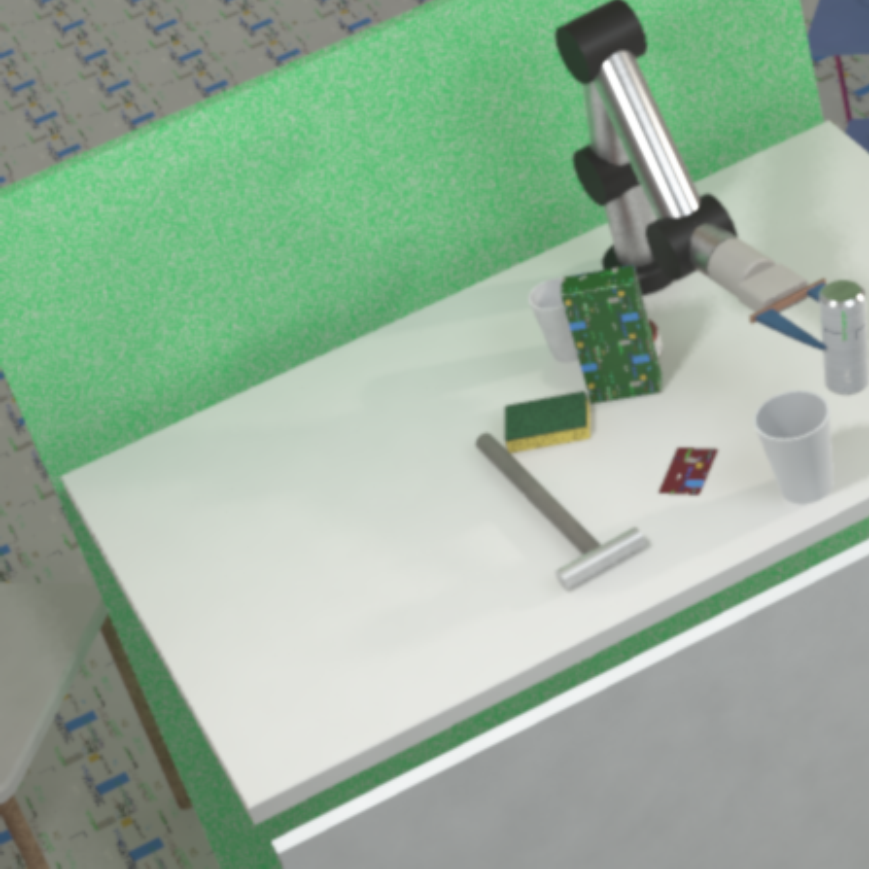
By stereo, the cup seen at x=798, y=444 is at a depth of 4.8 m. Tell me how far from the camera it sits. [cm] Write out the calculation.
Depth = 480.0 cm (given)
No estimate is needed, so the answer is 480.0 cm.
